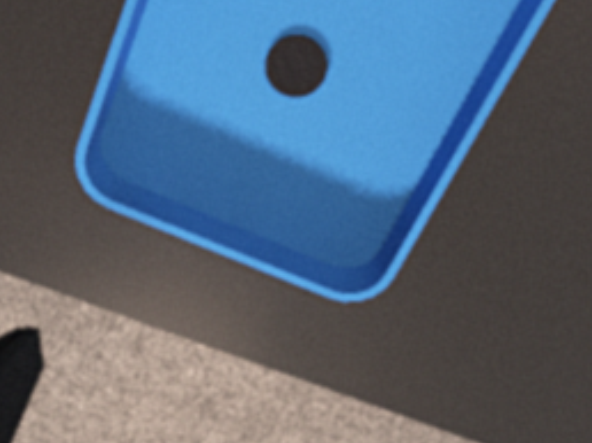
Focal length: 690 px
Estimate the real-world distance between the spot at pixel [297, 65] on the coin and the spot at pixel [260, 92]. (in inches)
Roughly 0.7 in
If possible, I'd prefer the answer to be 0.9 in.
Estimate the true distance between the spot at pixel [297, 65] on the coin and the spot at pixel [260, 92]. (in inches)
Roughly 0.7 in
